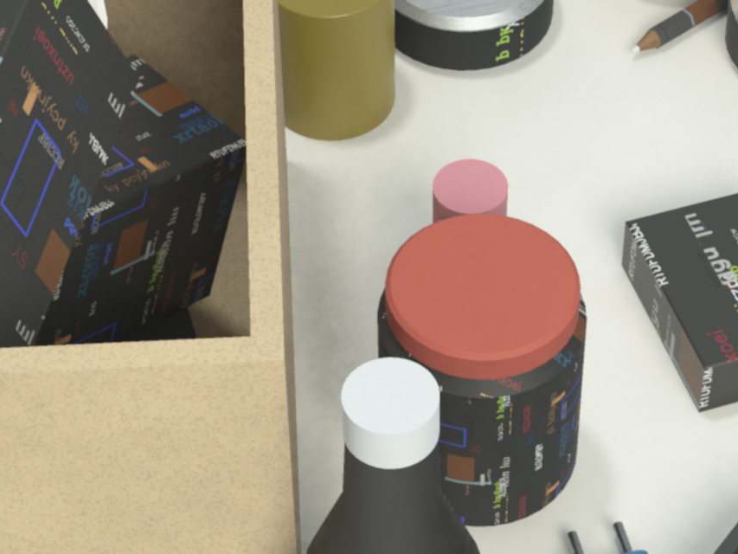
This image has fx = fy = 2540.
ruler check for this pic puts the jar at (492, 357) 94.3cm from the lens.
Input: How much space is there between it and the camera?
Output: 94.3cm from the camera.
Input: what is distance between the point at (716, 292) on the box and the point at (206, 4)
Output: I get 24.6cm.
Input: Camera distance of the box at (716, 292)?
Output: Depth: 106.4cm.
